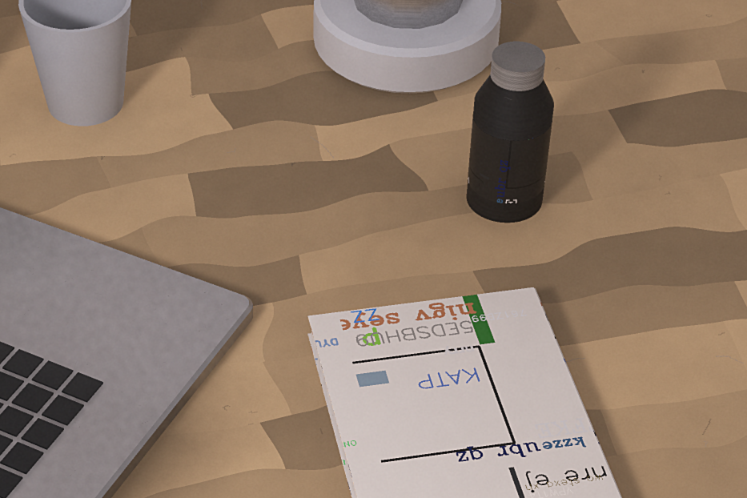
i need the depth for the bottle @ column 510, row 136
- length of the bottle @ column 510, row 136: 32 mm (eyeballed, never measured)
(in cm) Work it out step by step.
Actual size ≈ 11.0 cm
Opposite edges: (502, 221), (519, 41)
Size in pixels = sqrt((519 - 502)^2 + (221 - 41)^2) = 181 px
Focal length ≈ 1780 px
Depth = focal length * actual size / size in pixels = 1780 * 11.0 / 181 = 108.2 cm
